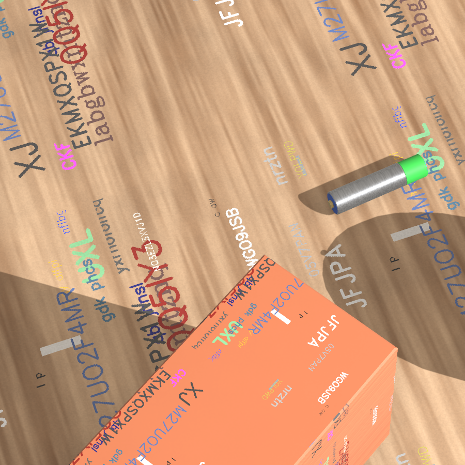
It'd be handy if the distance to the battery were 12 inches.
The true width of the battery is 0.4 inches.
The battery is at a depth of 29.5 inches.
